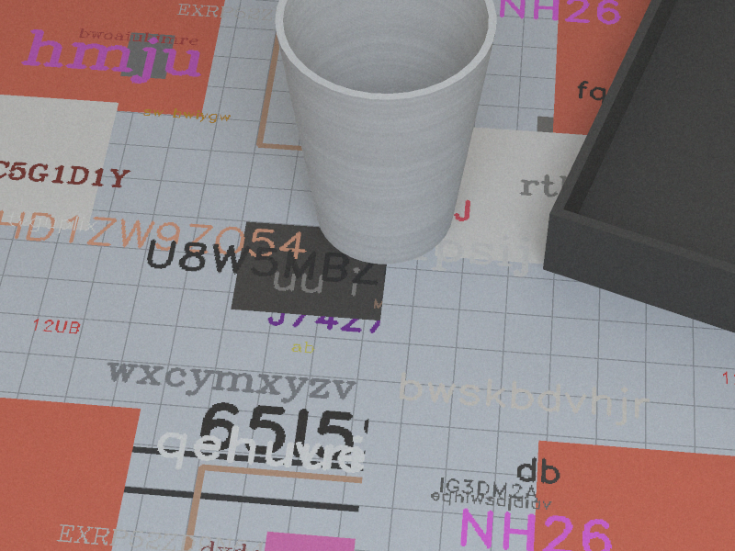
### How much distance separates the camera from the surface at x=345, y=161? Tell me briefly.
Approximately 691 mm.

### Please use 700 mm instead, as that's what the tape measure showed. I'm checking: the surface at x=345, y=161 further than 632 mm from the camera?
yes

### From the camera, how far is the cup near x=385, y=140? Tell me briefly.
That's 682 mm.

